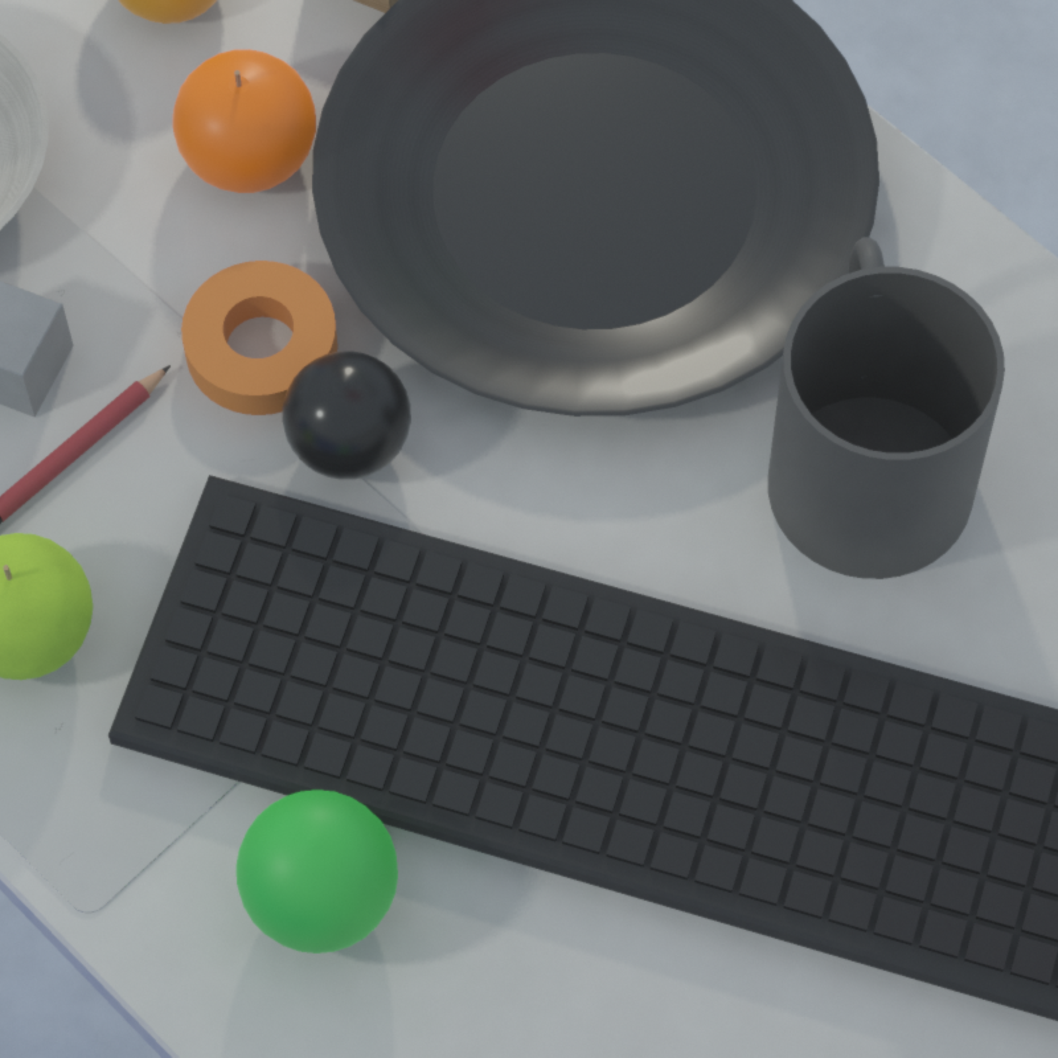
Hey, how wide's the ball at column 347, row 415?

Around 0.06 m, I'd say.

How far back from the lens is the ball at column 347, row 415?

Approximately 1.47 m.

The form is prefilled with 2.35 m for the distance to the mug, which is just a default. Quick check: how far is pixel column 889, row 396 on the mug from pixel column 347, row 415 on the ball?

Roughly 0.24 m.

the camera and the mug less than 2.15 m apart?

yes

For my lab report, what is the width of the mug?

Looks like 0.09 m.

